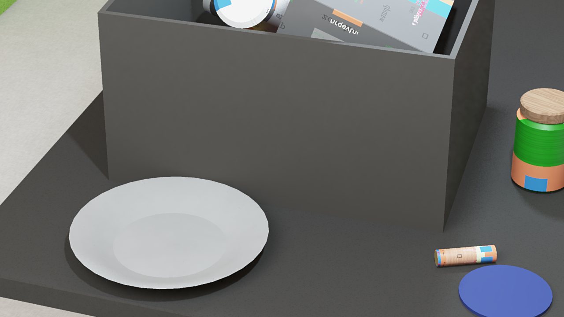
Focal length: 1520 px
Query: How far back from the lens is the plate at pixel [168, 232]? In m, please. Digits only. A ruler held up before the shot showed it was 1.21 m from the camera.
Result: 1.21
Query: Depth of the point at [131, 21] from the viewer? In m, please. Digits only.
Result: 1.19
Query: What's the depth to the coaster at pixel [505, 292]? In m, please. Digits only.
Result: 1.14
